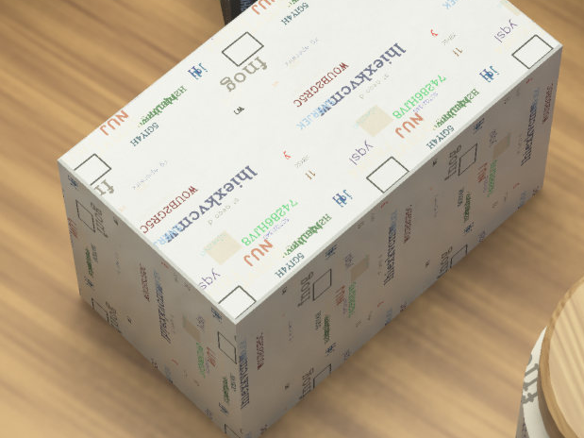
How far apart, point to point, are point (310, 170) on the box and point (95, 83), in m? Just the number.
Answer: 0.131
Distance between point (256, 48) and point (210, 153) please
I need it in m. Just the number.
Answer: 0.036
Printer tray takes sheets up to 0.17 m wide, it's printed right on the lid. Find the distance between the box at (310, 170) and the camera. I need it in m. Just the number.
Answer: 0.705
